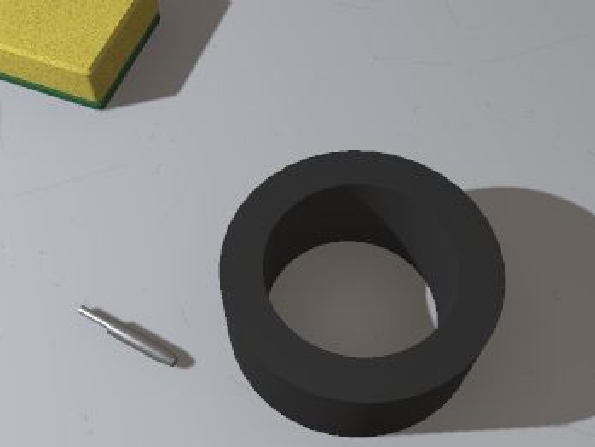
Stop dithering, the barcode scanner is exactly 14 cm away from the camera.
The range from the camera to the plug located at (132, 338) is 32 cm.
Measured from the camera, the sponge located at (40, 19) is 39 cm away.
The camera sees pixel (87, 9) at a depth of 39 cm.
